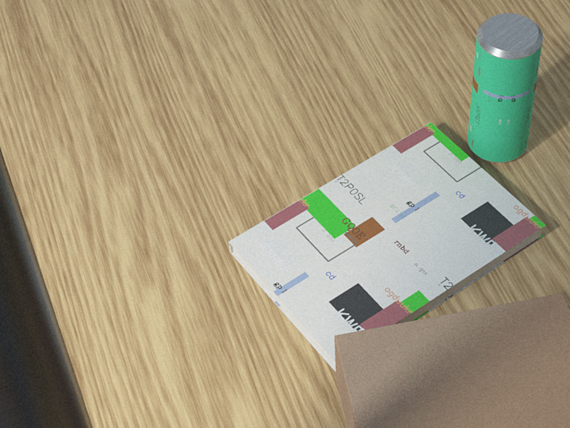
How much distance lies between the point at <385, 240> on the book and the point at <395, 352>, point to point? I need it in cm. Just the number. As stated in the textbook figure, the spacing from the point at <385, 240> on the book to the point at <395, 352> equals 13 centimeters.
13
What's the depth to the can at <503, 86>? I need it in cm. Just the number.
90
